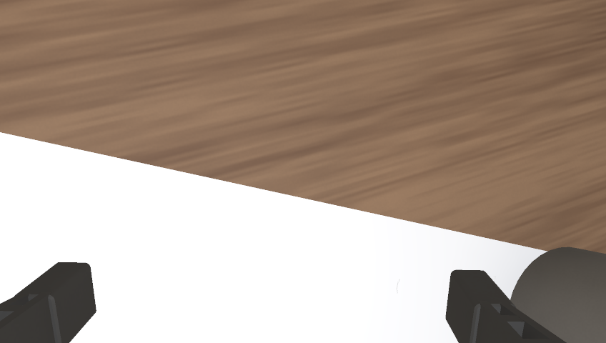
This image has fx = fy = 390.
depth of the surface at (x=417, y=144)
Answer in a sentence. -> That's 170 mm.
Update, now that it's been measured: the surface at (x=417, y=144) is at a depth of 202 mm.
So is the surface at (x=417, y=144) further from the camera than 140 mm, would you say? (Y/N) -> Y
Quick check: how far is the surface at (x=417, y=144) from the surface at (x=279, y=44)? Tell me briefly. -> 85 mm
